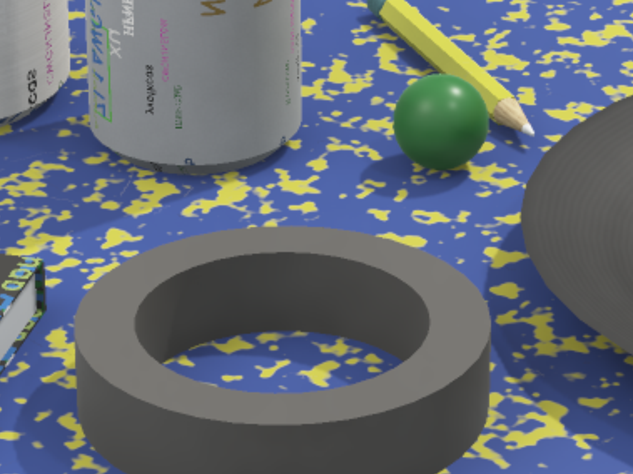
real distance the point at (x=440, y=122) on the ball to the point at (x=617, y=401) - 5 inches
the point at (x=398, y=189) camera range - 40 inches
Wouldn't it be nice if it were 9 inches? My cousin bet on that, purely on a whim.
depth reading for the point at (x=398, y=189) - 40 inches
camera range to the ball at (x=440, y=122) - 39 inches
